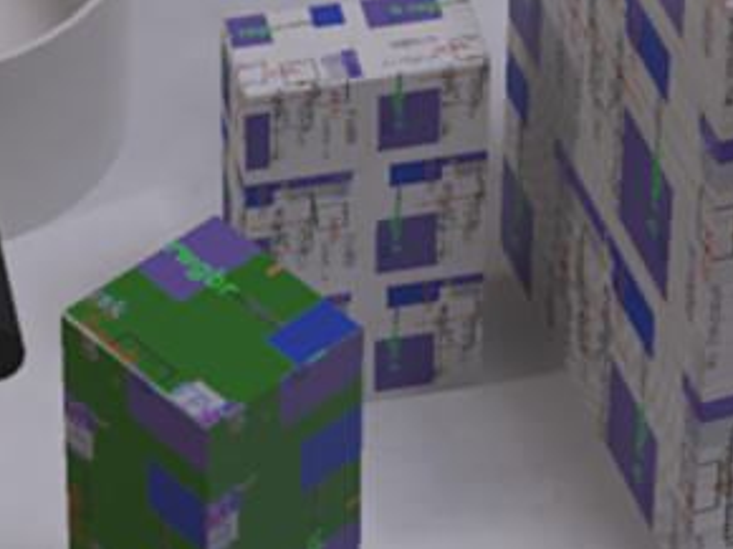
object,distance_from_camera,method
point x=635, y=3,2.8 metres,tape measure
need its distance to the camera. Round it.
2.8 metres
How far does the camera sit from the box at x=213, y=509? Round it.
2.7 metres
